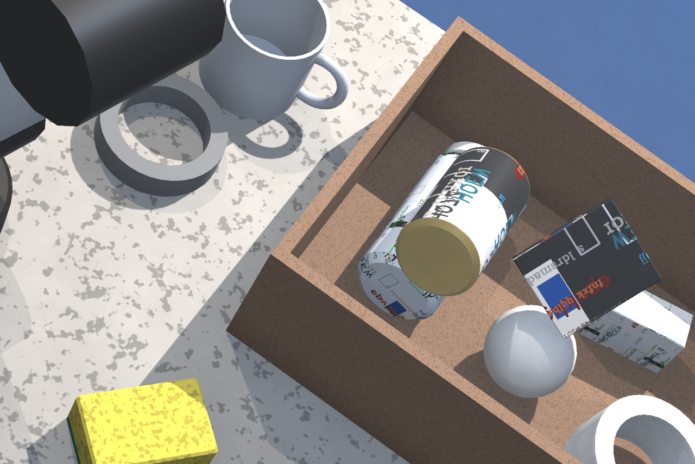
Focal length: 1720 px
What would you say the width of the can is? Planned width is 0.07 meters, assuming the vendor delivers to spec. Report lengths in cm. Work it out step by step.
Distance ≈ 126.9 cm
Edges: (429, 194), (498, 247)
Apparent size = √((498 - 429)² + (247 - 194)²) = 87 px
Physical size = distance · apparent size / focal length = 126.9 · 87 / 1720 = 6.4 cm
